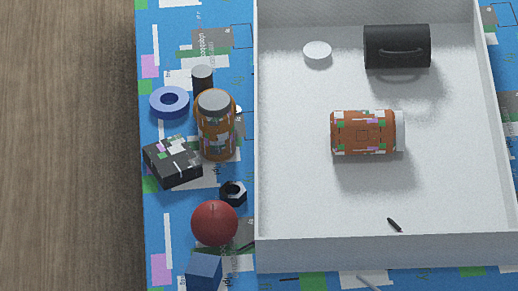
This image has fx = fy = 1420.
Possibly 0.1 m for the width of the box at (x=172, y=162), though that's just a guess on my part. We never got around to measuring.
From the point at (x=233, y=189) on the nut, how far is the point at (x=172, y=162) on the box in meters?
Approx. 0.11 m

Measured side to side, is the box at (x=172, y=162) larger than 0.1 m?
No

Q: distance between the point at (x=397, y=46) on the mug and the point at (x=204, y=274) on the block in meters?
Approx. 0.59 m

